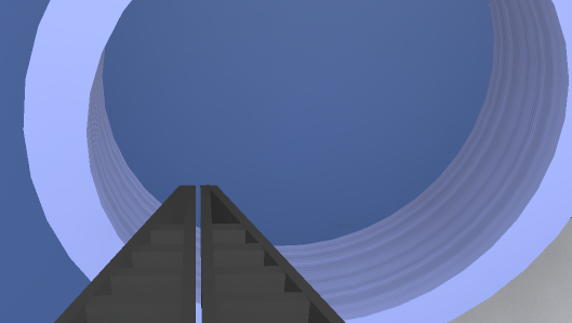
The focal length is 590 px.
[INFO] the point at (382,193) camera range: 5.2 in
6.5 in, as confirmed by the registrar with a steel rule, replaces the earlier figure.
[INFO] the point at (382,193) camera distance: 6.5 in
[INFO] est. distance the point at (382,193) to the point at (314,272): 1.1 in
